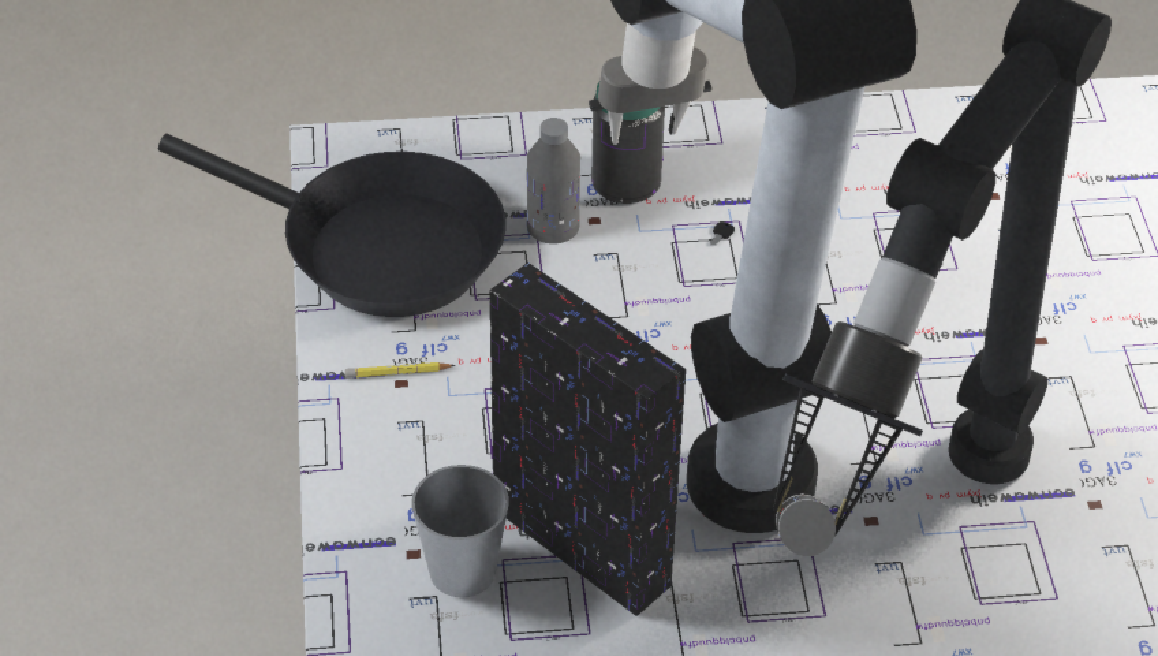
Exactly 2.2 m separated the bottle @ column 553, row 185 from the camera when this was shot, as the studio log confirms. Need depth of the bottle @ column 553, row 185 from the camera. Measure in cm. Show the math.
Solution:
Distance ~ 220.0 cm (from the question)
So the depth is 220.0 cm.
